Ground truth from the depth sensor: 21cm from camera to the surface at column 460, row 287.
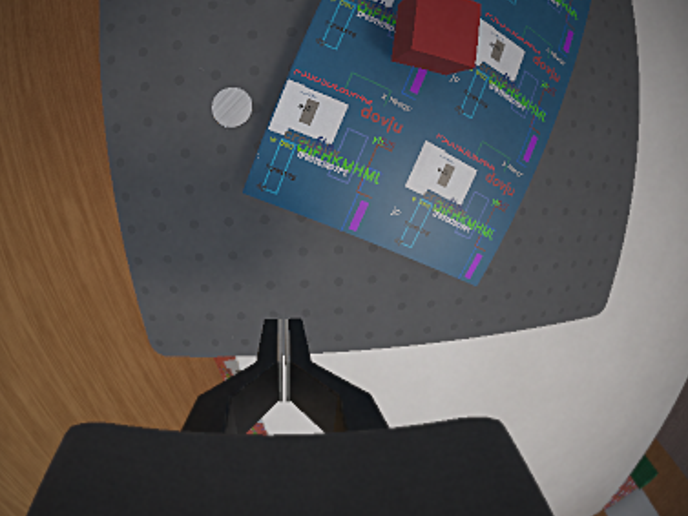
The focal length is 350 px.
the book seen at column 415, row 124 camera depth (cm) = 16
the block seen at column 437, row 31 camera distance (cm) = 11
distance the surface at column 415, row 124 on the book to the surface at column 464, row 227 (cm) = 6
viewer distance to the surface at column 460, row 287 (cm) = 21
